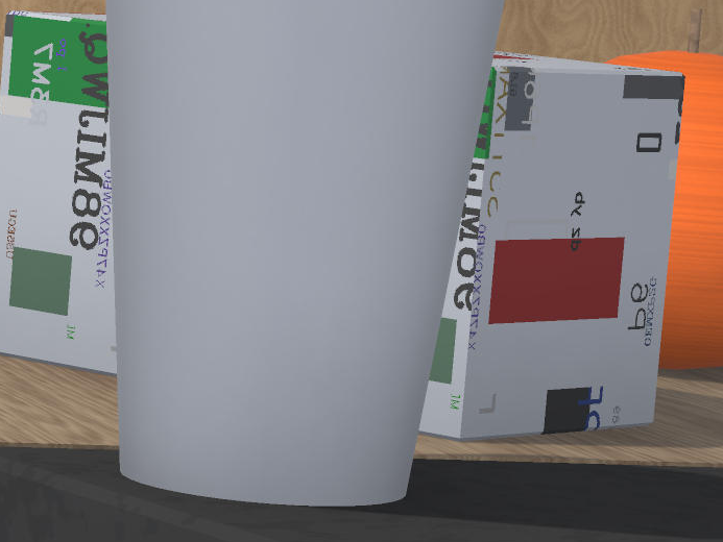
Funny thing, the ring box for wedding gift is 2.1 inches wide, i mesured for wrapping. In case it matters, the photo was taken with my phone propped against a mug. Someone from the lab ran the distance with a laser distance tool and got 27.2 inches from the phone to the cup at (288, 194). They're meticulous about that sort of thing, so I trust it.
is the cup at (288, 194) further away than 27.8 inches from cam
no
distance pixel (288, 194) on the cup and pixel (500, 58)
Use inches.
5.7
